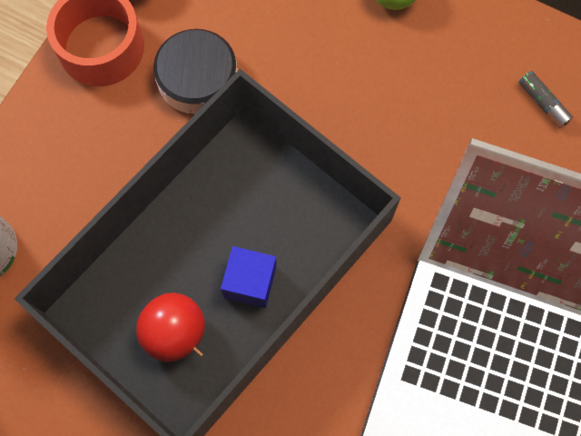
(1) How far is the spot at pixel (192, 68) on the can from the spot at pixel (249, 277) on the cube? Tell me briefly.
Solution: Roughly 22.9 cm in a straight line.
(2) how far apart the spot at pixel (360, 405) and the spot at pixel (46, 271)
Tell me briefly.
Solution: Roughly 31.6 cm in a straight line.
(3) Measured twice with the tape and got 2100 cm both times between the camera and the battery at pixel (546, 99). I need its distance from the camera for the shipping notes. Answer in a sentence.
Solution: That 2100 cm doesn't fit this picture. I'd estimate 87.6 cm.
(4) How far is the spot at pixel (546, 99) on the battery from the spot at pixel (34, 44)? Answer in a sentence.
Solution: It comes to 114.3 cm.
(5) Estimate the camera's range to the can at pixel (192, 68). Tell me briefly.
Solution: Approximately 86.6 cm.
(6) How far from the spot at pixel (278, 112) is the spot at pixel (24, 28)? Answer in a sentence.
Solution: I'd say 105.3 cm.
